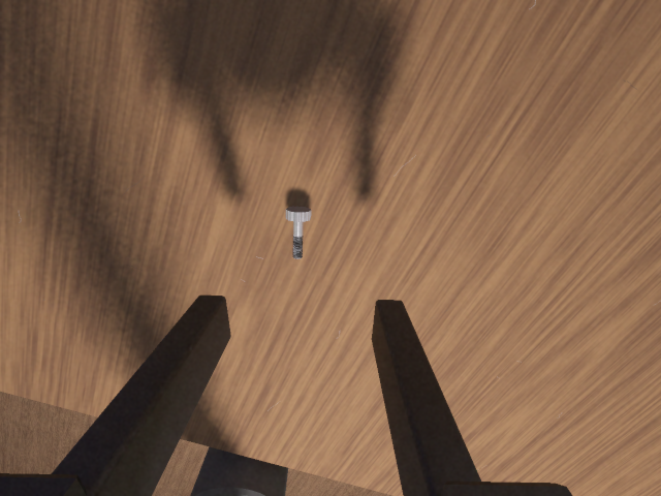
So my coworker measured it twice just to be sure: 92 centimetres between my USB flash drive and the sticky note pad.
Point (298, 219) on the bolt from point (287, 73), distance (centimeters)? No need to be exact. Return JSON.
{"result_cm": 7}
